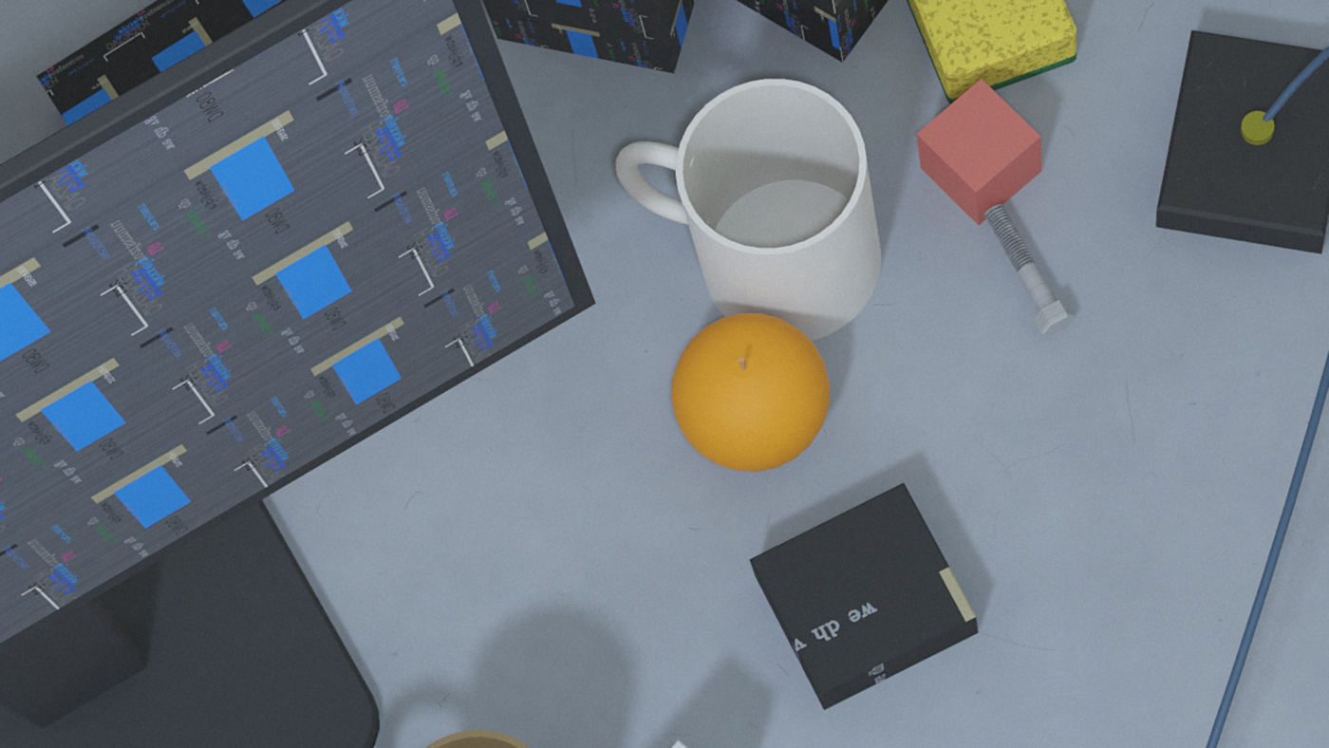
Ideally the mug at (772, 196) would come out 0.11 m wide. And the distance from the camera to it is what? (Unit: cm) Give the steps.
True size: about 9.3 cm
Edge pixels: (699, 263), (861, 137)
Size in pixels = sqrt((861 - 699)^2 + (263 - 137)^2) = 205 px
Focal length: about 3370 px
Depth = focal length * true size / size in pixels = 3370 * 9.3 / 205 = 152.9 cm
